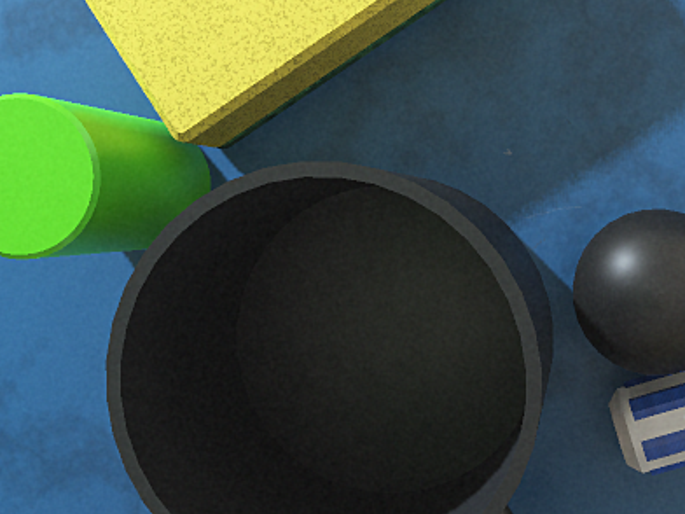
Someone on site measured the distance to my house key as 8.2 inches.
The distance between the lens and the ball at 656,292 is 9.4 inches.
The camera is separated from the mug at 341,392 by 11.5 inches.
